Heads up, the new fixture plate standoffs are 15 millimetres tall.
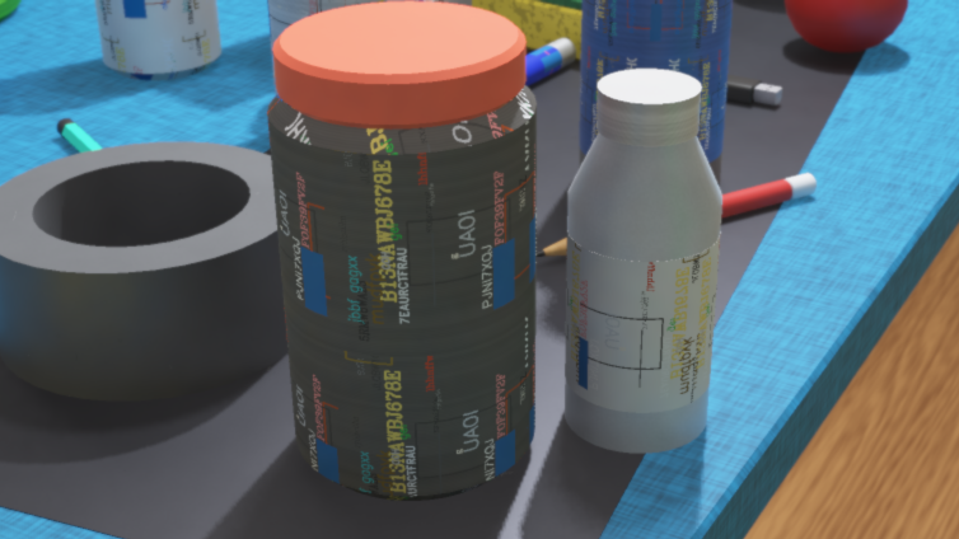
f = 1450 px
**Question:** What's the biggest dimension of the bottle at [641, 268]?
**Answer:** 119 millimetres

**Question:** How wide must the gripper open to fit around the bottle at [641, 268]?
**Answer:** 45 millimetres

